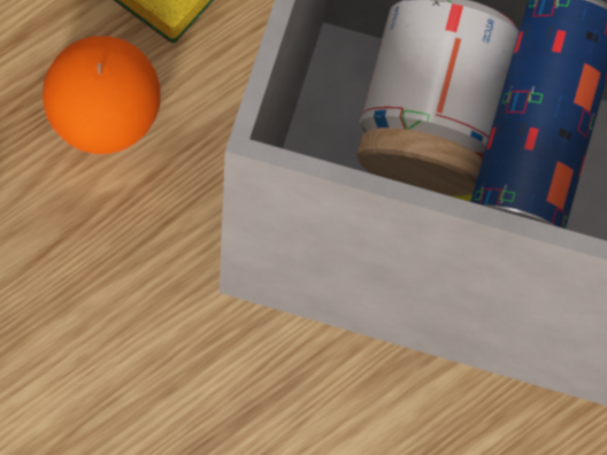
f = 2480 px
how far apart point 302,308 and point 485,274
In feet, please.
0.6 ft
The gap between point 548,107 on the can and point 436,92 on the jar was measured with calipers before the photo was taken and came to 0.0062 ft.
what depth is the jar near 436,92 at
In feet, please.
4.4 ft
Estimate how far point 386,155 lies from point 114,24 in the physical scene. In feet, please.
0.9 ft
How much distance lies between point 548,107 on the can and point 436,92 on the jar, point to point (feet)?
About 0.2 ft, going by the photo. Is 0.0062 ft a typo?
